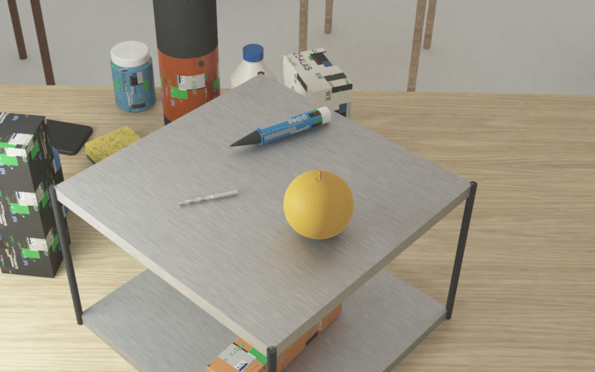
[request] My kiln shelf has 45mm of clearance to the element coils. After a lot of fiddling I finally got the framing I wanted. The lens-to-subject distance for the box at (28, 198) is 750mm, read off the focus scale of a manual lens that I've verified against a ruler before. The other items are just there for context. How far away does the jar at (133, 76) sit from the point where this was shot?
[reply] 989mm from the camera.
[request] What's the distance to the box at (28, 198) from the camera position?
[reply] No need to estimate: it's 750mm.
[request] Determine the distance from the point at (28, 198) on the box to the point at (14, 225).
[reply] It comes to 39mm.
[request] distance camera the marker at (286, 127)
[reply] 720mm.
